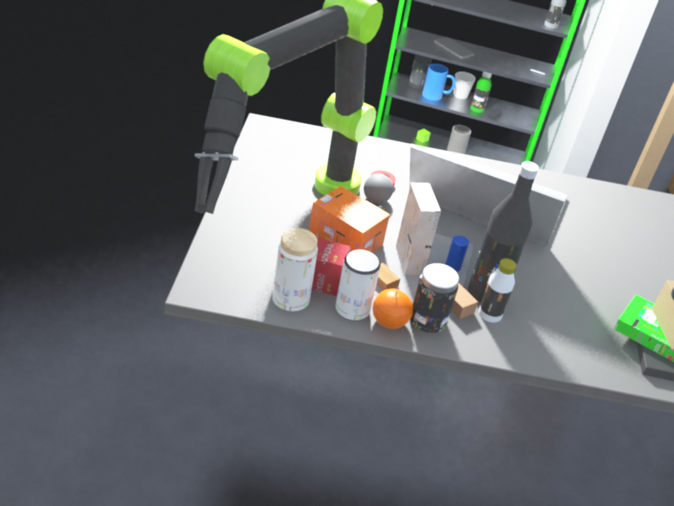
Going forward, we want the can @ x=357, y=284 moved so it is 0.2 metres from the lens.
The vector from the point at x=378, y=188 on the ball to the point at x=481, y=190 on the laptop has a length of 0.22 metres.
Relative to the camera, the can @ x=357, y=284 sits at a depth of 1.43 metres.
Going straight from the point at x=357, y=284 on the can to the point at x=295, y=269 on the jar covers 0.11 metres.
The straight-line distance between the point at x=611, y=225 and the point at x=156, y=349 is 1.3 metres.
